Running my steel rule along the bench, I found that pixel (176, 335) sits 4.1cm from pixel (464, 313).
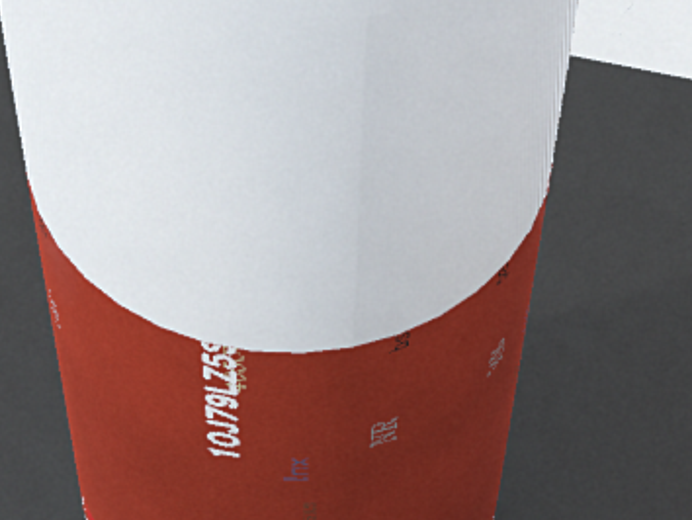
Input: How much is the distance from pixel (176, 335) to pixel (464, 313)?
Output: From what you told me, 4.1cm.
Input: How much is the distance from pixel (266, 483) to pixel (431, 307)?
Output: It comes to 4.7cm.
